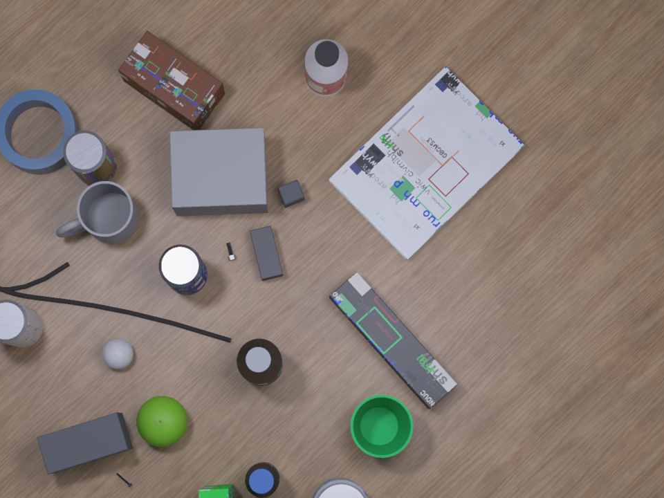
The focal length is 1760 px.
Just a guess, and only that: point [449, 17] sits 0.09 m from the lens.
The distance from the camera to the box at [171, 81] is 2.22 m.
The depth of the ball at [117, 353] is 2.22 m.
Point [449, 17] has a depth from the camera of 2.31 m.
